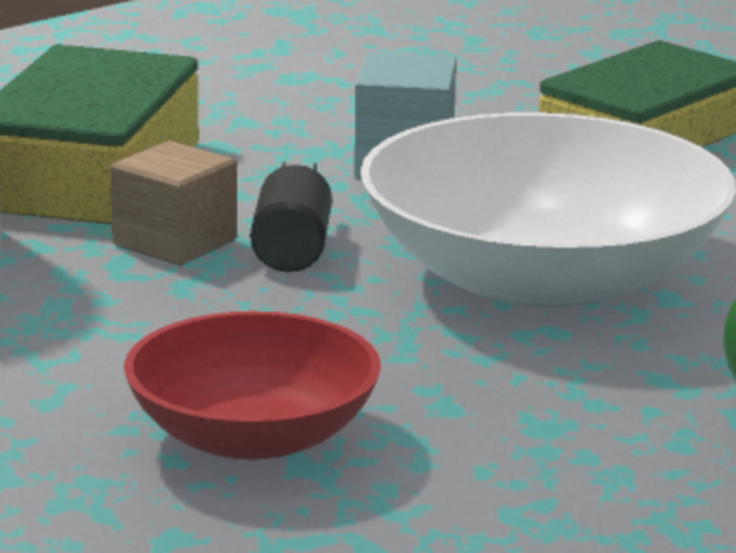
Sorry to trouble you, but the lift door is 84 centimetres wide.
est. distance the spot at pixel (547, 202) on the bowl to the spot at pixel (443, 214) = 5 centimetres
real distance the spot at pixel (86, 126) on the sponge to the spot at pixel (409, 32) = 29 centimetres
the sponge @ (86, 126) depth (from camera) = 96 centimetres
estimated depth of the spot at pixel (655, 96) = 104 centimetres
